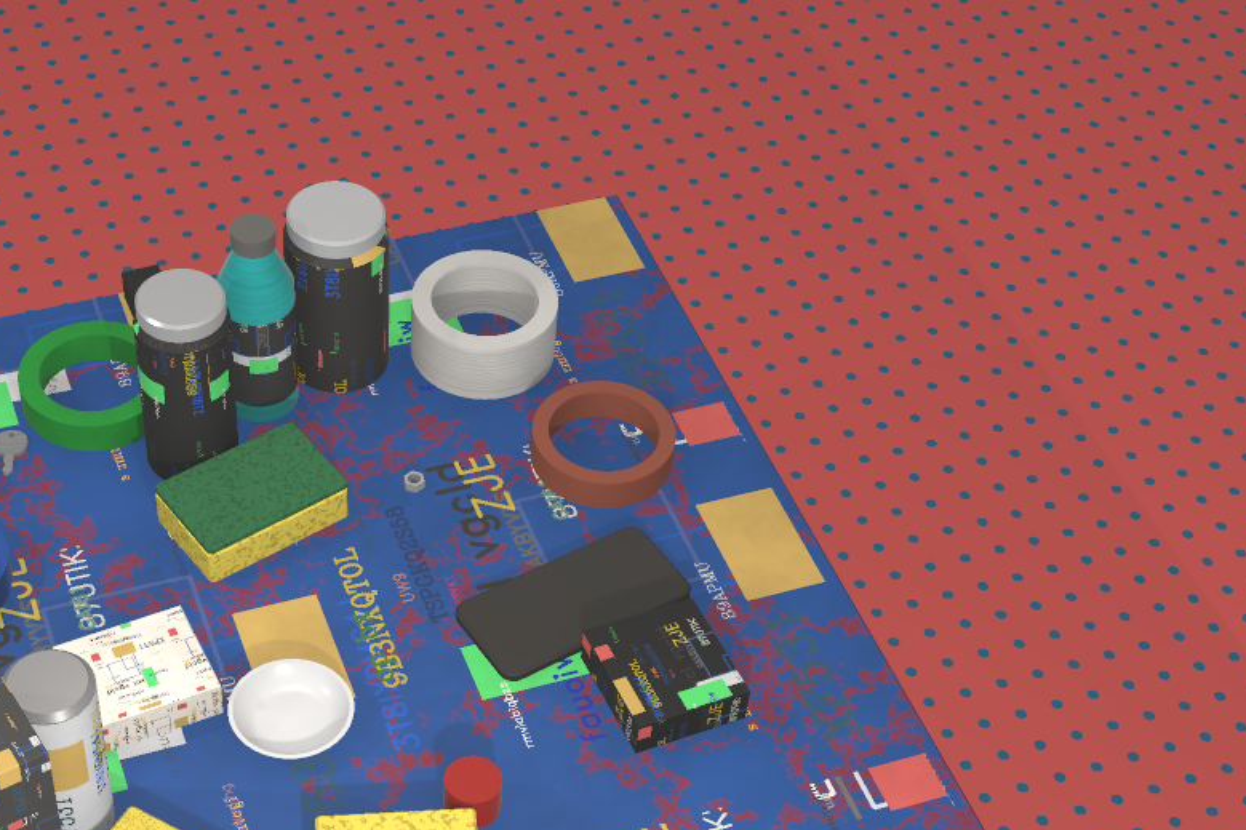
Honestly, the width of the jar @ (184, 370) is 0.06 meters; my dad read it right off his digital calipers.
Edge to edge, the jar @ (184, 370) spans 0.06 meters.
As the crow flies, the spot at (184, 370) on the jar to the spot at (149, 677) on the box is 0.2 meters.
